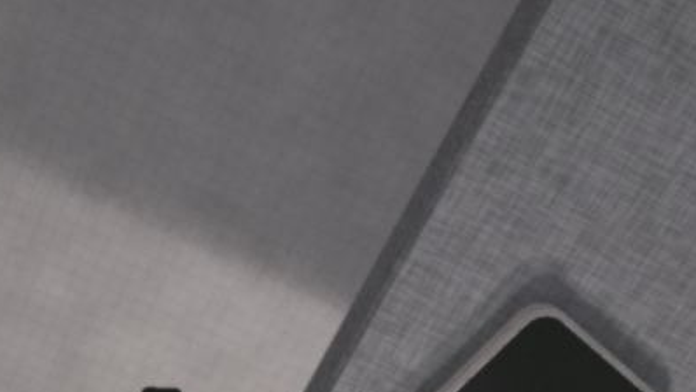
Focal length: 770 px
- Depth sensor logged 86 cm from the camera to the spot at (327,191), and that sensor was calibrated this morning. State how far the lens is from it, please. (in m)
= 0.86
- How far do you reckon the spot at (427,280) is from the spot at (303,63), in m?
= 0.596
